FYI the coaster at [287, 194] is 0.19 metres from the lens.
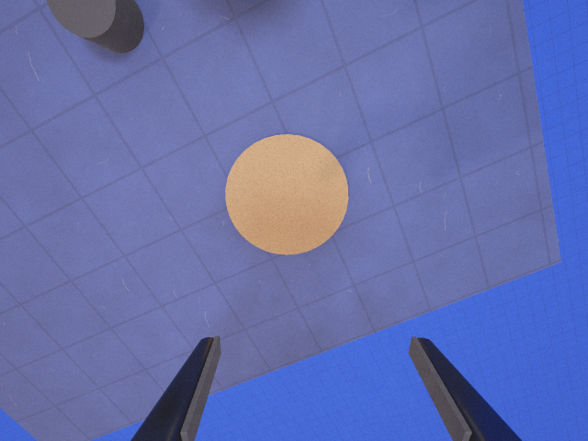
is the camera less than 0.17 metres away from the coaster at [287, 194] No
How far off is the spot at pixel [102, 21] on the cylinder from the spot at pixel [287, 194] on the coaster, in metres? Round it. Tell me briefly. 0.14 metres
